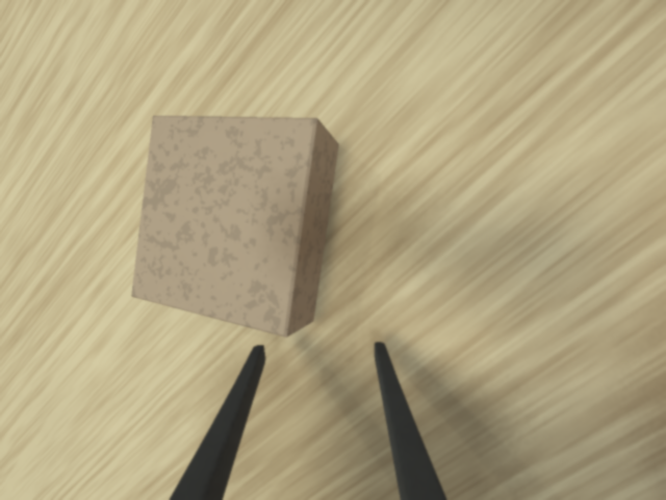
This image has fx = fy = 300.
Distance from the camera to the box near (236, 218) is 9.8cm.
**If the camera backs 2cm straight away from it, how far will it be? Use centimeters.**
11.8cm

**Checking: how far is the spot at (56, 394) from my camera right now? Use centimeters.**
16cm

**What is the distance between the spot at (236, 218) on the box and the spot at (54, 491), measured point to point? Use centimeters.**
19.3cm

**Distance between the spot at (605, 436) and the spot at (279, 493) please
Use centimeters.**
11.4cm

